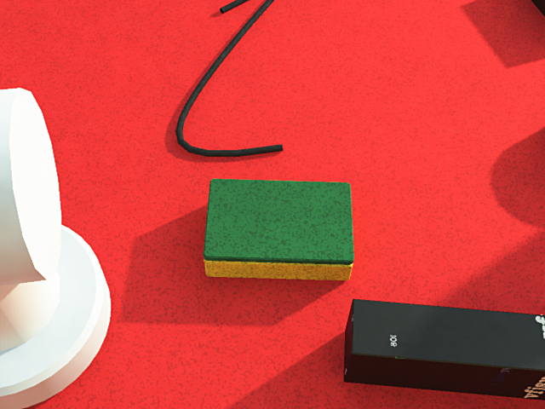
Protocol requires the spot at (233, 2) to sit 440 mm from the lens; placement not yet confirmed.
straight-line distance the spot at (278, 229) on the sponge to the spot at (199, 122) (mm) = 146
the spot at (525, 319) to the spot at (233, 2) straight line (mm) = 407
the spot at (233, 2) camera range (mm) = 672
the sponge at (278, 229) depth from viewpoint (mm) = 497
